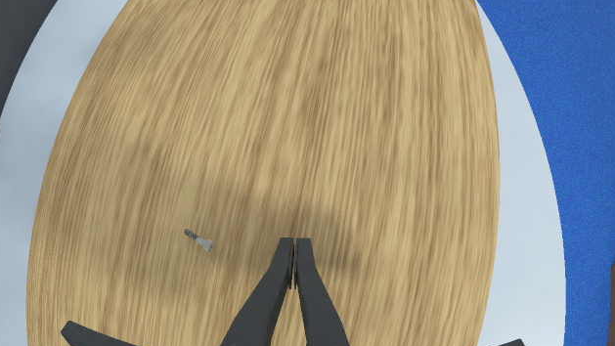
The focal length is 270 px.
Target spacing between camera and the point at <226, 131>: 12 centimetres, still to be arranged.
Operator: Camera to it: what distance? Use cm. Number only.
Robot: 13.6
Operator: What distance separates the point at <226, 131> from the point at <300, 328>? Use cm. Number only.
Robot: 10.1
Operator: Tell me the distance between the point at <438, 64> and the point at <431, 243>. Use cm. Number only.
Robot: 9.2
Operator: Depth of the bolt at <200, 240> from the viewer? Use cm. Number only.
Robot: 11.7
